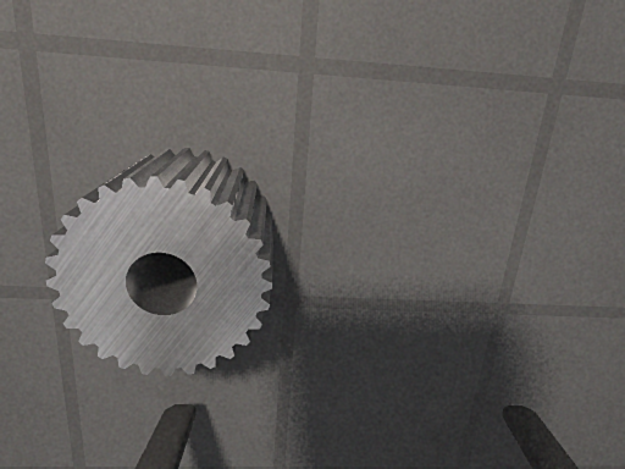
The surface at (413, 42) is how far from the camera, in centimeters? 7.8 cm
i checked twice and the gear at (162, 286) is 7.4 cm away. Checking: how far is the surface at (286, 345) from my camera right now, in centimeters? 9.7 cm
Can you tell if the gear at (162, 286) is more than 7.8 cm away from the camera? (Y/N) N
